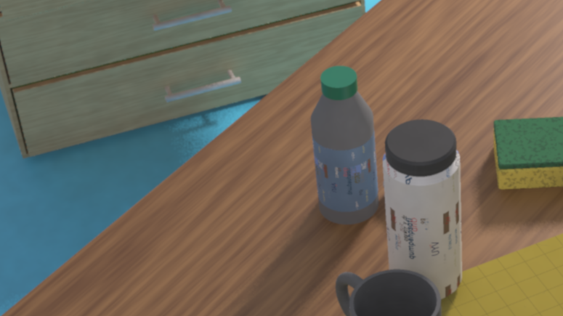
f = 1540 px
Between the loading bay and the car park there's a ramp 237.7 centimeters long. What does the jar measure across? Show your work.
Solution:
Distance ≈ 120.6 cm
Opposite edges: (386, 210), (460, 208)
Apparent size = √((460 - 386)² + (210 - 208)²) = 74 px
True size = distance × apparent size / focal length = 120.6 × 74 / 1540 = 5.8 cm
